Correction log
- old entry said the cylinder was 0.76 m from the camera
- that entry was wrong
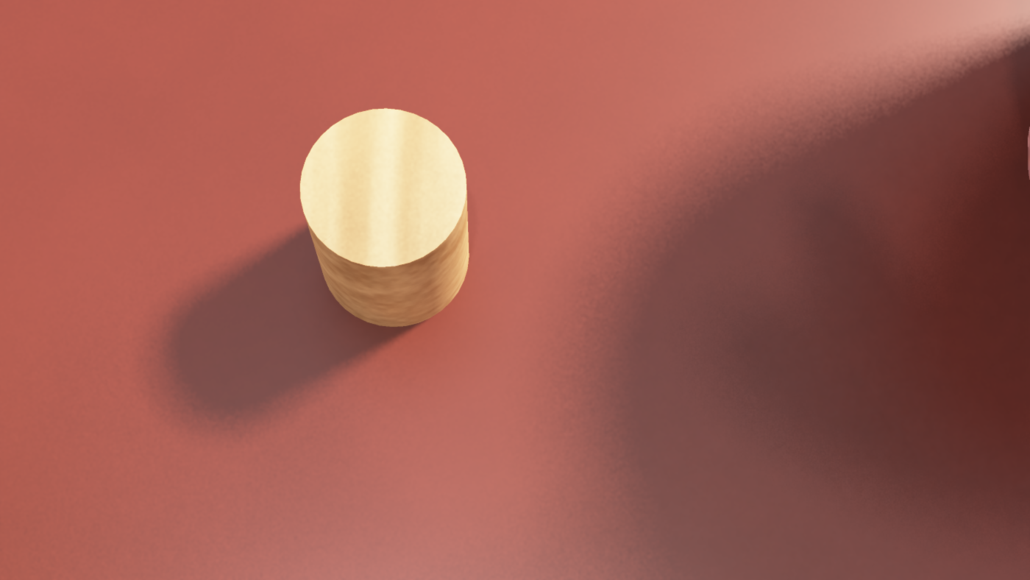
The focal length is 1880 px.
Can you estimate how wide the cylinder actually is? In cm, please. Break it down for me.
Depth ≈ 30.1 cm
Edges: (306, 220), (466, 215)
Size in pixels = sqrt((466 - 306)^2 + (220 - 215)^2) = 160 px
Actual size = depth * size in pixels / focal length = 30.1 * 160 / 1880 = 2.6 cm
